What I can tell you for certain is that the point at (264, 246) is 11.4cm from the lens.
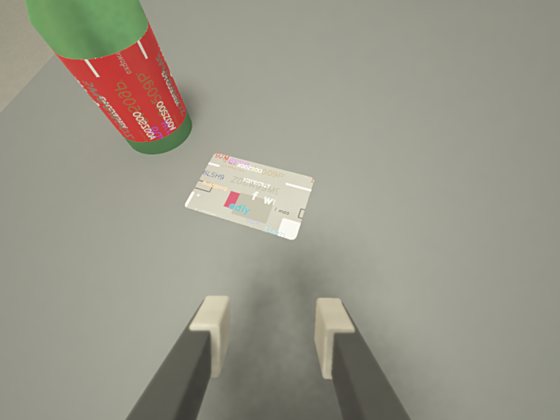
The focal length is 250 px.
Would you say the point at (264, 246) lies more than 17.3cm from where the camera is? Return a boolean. false
